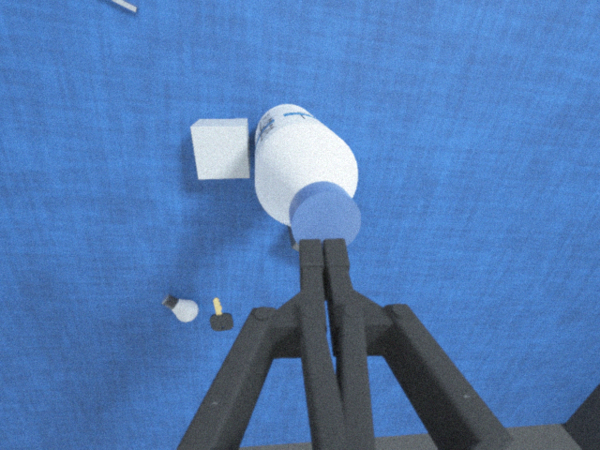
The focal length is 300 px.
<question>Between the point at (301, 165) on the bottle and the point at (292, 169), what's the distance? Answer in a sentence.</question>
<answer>A straight line from the point at (301, 165) on the bottle to the point at (292, 169) would be 0.5 cm long.</answer>
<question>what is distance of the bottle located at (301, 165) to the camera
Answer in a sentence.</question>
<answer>In camera coordinates, the bottle located at (301, 165) has a depth of 14.4 cm.</answer>
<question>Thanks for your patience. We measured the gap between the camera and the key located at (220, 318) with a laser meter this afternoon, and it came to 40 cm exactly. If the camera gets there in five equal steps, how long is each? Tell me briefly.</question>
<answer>Going by the figure you gave, it's 8 cm.</answer>
